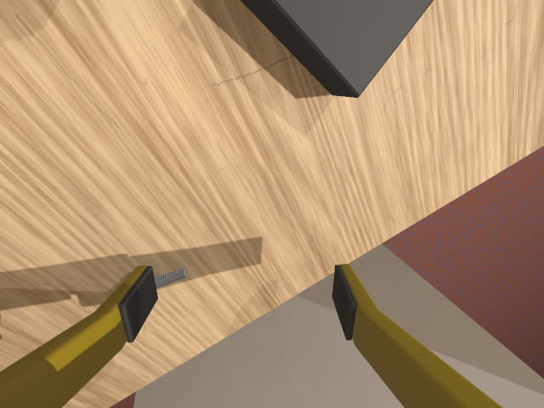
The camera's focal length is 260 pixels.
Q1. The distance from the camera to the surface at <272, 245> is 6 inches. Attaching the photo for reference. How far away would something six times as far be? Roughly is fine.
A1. 36 inches.

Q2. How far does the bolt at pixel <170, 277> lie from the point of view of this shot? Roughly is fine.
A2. Roughly 5 inches.

